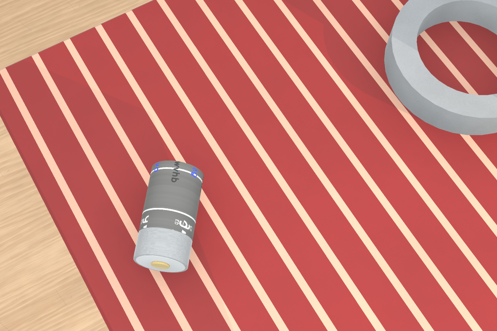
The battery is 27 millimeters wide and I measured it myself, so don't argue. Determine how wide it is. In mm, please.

27

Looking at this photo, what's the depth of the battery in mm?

362

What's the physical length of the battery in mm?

57

